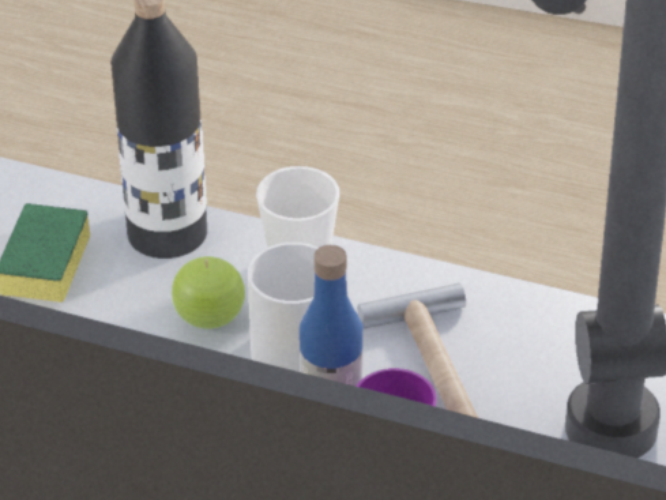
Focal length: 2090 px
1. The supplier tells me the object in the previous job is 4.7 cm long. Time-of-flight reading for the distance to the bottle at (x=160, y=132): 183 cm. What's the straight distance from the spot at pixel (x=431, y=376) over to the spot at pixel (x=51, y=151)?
157 cm.
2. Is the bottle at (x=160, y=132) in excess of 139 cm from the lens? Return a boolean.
True
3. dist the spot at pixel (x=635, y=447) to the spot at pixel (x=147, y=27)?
54 cm.
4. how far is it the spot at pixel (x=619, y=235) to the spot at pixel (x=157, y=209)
47 cm.
